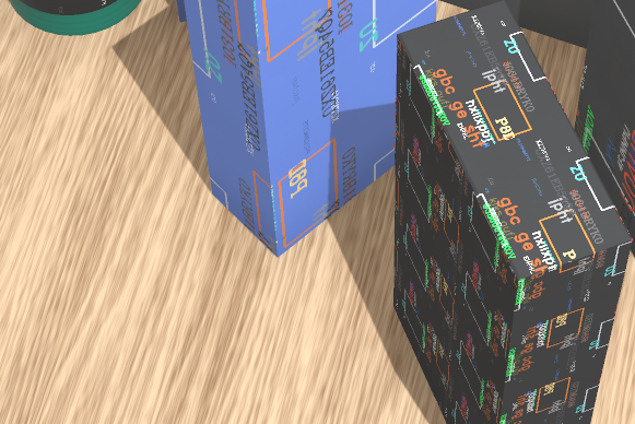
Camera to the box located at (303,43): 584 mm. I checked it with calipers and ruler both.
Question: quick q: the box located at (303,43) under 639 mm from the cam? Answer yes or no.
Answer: Yes.

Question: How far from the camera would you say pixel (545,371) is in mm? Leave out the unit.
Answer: 543

